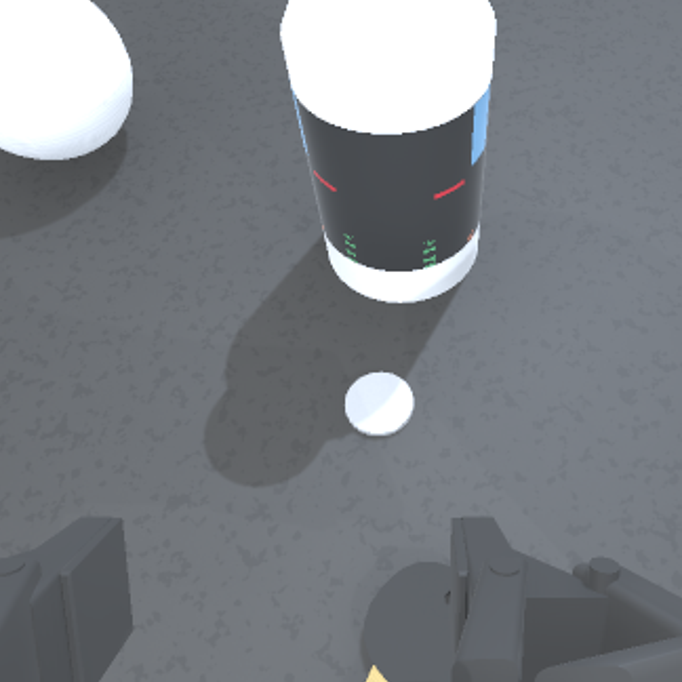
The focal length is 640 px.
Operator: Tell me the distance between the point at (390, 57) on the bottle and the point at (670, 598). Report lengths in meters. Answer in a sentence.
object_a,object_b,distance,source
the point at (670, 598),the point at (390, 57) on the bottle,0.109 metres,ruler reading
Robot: It comes to 0.109 metres.
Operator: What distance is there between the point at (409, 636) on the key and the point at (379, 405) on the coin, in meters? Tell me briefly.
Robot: 0.059 metres
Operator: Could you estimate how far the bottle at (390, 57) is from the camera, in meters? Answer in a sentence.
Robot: The depth is 0.128 metres.
